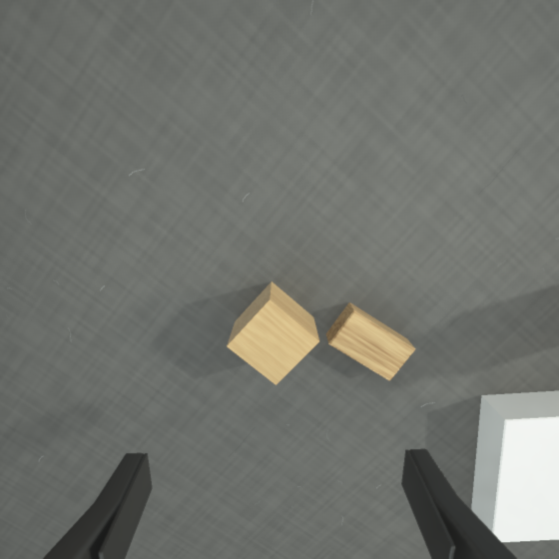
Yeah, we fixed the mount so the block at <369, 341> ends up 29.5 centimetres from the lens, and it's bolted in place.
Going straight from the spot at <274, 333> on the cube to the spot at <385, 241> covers 12.2 centimetres.
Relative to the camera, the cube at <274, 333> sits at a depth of 26.4 centimetres.
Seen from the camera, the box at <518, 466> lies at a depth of 30.9 centimetres.
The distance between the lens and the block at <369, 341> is 29.5 centimetres.
